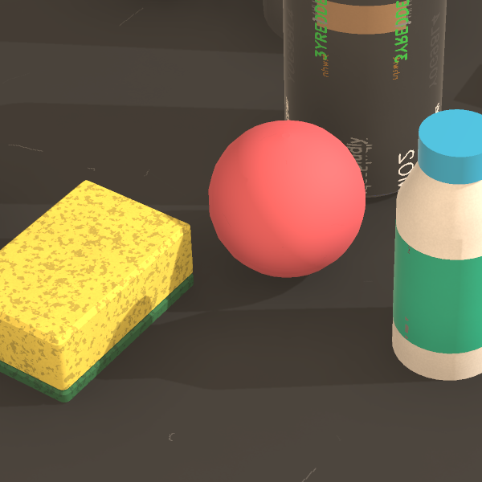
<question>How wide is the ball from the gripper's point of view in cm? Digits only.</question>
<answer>6.5</answer>
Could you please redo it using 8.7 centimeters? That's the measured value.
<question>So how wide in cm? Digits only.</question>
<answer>8.7</answer>
